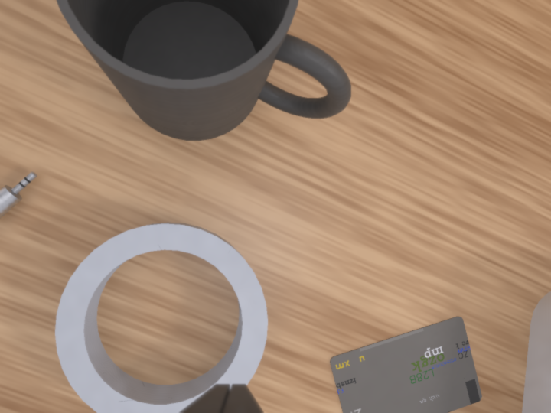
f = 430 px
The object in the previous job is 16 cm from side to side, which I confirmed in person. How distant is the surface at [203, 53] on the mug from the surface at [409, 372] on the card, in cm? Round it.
22 cm
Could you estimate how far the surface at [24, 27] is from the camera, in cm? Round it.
23 cm
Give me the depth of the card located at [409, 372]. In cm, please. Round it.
26 cm
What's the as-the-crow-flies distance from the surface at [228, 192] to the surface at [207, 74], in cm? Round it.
7 cm
